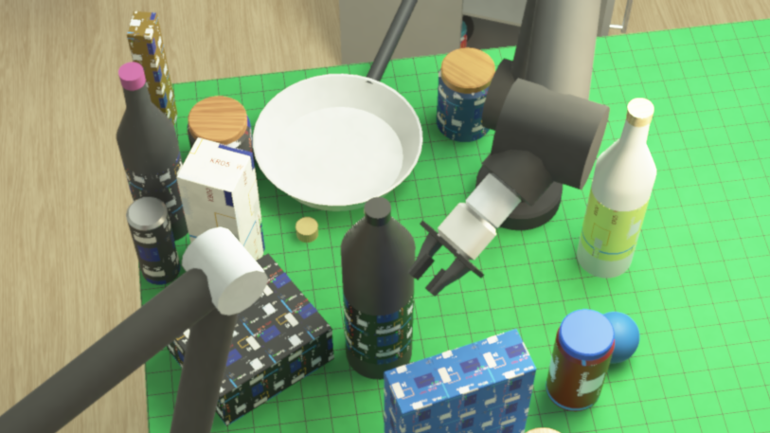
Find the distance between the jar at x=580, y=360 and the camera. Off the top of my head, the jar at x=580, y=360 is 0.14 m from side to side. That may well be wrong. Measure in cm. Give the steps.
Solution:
True size: about 6.8 cm
Opposite edges: (552, 353), (607, 367)
Size in pixels = sqrt((607 - 552)^2 + (367 - 353)^2) = 57 px
Focal length: about 1310 px
Depth = focal length * true size / size in pixels = 1310 * 6.8 / 57 = 156.3 cm
